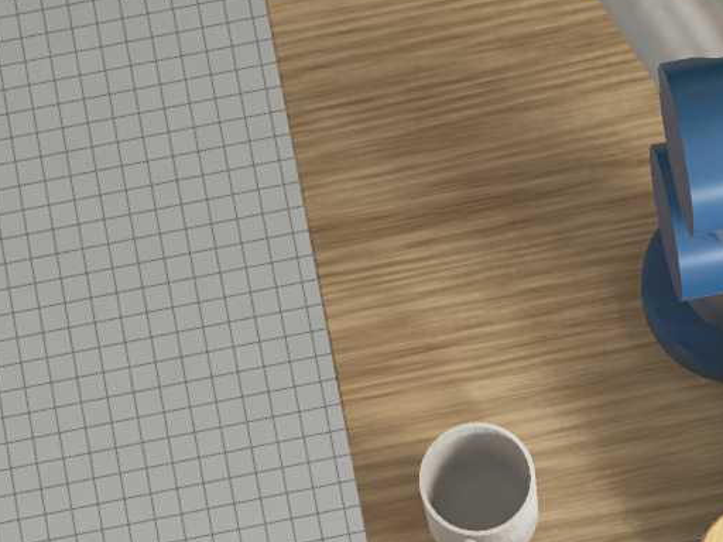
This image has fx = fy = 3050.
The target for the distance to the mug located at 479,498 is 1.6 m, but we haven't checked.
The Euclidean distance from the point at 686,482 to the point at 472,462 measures 0.15 m.
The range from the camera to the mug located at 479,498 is 2.12 m.
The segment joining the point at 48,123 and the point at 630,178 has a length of 1.1 m.
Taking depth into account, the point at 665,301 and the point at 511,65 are 0.22 m apart.
